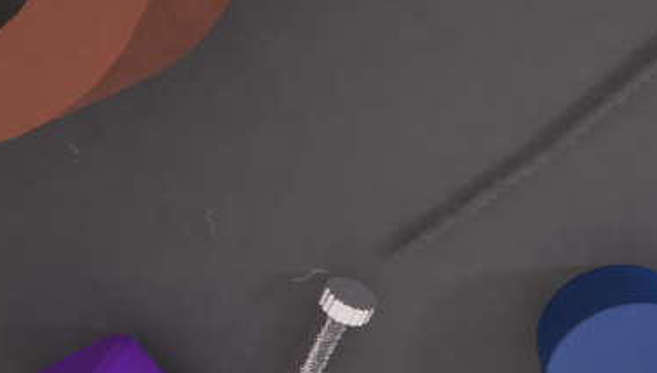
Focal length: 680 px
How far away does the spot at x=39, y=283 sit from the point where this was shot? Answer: 0.202m.
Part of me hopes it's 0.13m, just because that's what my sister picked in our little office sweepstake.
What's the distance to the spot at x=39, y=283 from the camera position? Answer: 0.202m, roughly.
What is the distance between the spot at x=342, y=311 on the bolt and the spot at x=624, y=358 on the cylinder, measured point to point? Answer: It's about 0.071m.
